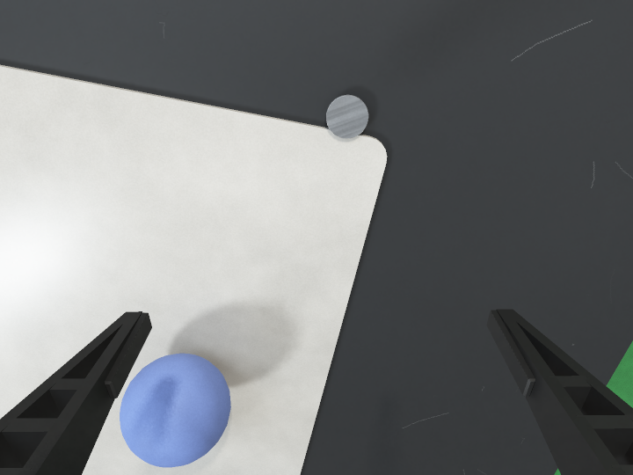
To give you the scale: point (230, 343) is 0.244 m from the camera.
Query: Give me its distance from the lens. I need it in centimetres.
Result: 24.4
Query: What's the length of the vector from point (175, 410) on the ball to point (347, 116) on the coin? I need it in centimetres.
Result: 15.9
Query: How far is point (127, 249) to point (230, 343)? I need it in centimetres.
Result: 7.8
